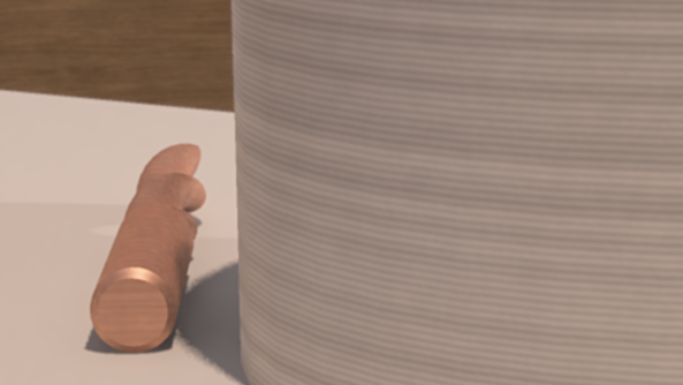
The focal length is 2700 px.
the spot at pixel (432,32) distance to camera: 232mm
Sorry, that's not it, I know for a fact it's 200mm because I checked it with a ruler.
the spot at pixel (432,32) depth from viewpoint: 200mm
